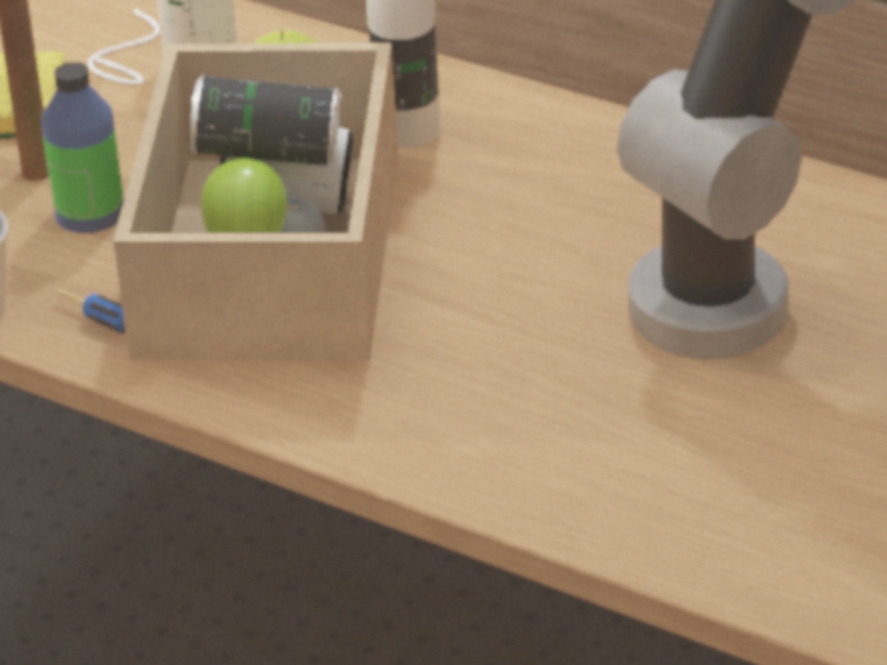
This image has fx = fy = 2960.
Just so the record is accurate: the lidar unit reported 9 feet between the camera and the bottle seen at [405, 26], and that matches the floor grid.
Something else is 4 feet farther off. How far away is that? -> Going by the figure you gave, it's 13 feet.
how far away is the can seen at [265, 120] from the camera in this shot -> The depth is 9 feet.
